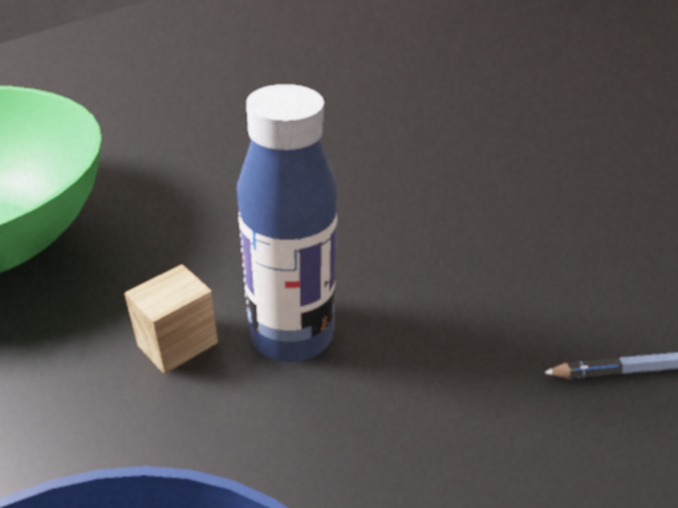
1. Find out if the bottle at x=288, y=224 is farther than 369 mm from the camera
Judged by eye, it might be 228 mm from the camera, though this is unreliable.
no
